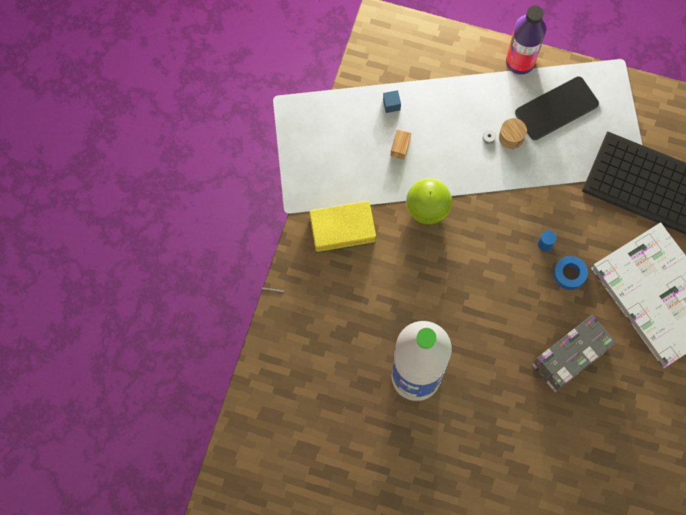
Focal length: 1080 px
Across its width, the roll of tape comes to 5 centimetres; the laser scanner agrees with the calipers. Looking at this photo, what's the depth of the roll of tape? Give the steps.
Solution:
Real size = 5.0 cm (given)
Endpoints: (558, 261), (582, 284)
Apparent size = √((582 − 558)² + (284 − 261)²) = 33 px
Distance from the camera = focal length × real size / apparent size = 1080 × 5.0 / 33 = 163.6 cm
